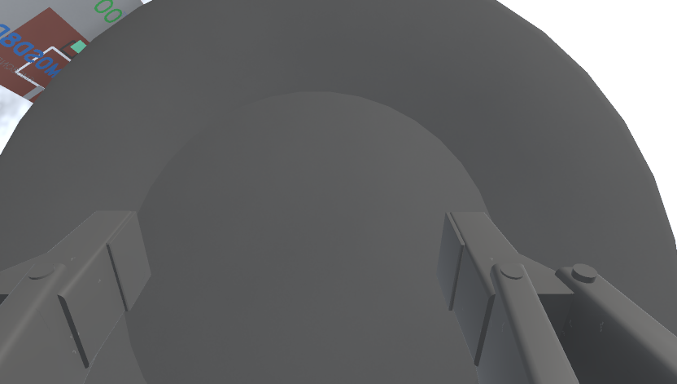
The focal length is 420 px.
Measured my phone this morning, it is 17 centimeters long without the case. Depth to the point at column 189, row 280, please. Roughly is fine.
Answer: ~17 centimeters
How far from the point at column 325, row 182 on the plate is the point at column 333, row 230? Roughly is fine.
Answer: ~2 centimeters
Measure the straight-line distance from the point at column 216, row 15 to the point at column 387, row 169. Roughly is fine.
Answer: ~10 centimeters
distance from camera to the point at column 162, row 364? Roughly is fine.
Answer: ~17 centimeters
